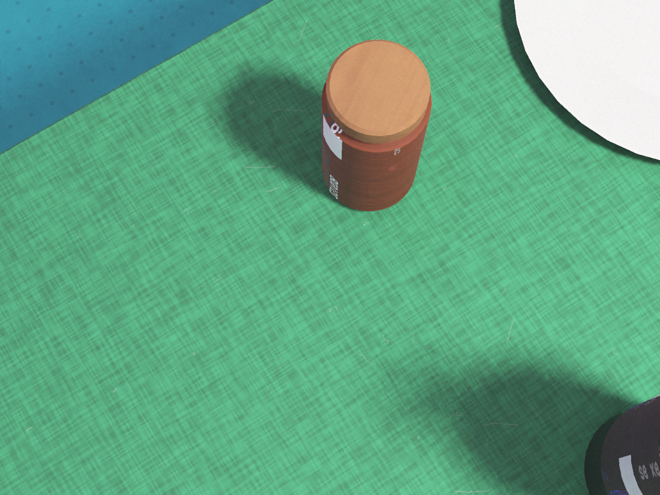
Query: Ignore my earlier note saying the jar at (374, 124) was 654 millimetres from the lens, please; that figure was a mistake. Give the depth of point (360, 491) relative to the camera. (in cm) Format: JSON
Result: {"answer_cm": 63.9}
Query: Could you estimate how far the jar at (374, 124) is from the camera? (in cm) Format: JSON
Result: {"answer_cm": 56.2}
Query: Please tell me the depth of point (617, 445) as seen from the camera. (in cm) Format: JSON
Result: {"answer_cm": 57.4}
